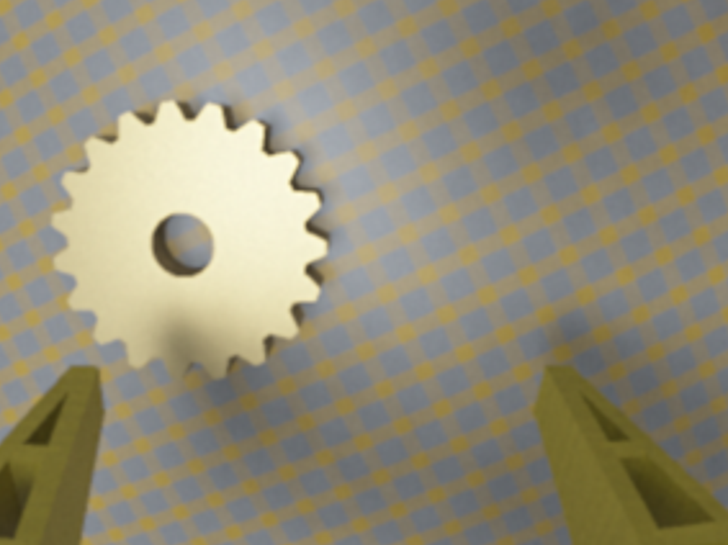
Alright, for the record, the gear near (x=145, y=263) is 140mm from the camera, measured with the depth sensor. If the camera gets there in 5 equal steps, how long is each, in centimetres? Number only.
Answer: 2.8
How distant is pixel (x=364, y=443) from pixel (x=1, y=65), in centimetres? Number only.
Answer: 10
